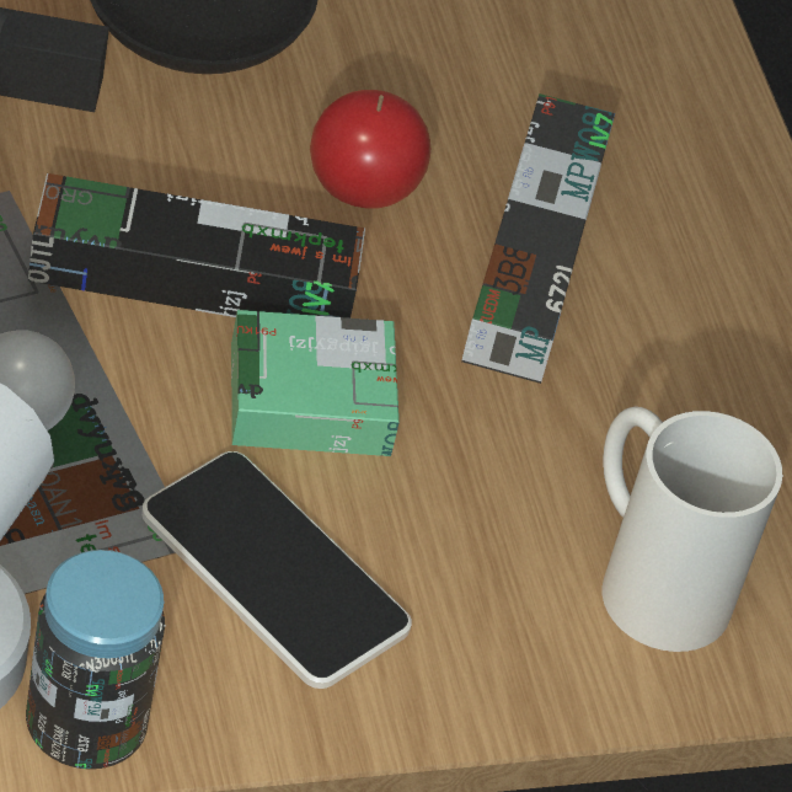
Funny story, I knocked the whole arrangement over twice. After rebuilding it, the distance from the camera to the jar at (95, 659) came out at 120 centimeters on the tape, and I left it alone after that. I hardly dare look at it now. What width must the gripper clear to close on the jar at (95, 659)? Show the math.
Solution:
Depth = 120.0 cm, as given
Endpoints: (33, 649), (156, 669)
Size in pixels = sqrt((156 - 33)**2 + (669 - 649)**2) = 125 px
Focal length ~ 3480 px
Actual size = depth * size in pixels / focal length = 120.0 * 125 / 3480 = 4.3 cm
